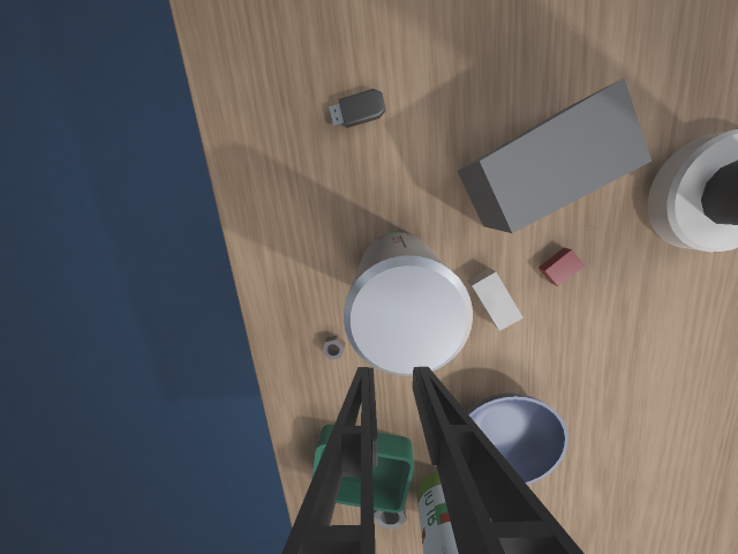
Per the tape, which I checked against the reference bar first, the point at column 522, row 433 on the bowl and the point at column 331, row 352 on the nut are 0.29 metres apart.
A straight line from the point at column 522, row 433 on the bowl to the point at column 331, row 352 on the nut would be 0.29 metres long.
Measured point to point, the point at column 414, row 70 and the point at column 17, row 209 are 2.198 metres apart.
